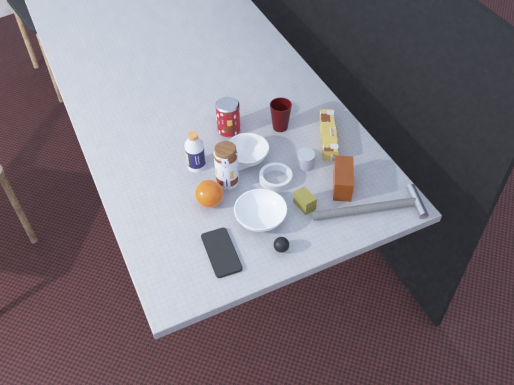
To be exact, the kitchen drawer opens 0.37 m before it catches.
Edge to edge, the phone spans 0.07 m.
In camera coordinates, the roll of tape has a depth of 1.7 m.
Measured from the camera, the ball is 1.48 m away.
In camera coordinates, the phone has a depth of 1.51 m.
